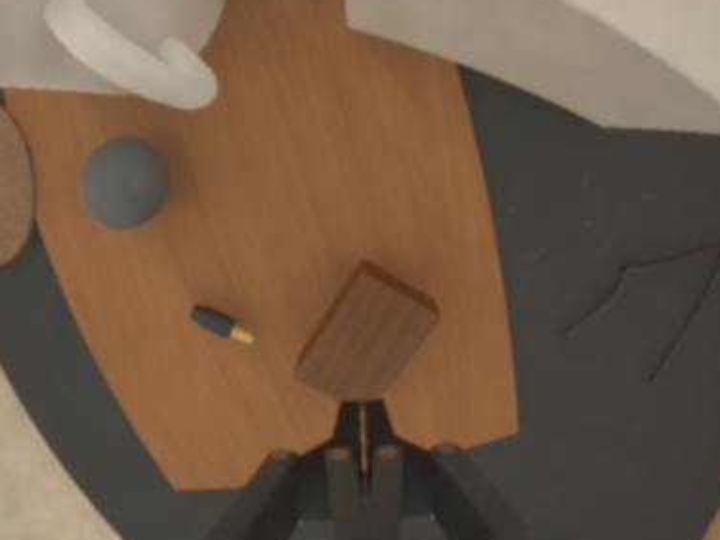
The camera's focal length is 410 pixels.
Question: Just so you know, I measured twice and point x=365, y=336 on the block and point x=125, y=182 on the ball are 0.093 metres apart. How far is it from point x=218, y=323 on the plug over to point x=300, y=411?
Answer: About 0.054 metres.

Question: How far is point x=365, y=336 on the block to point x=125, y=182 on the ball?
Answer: 0.093 metres.

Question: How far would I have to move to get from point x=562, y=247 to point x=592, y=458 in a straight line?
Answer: About 0.132 metres.

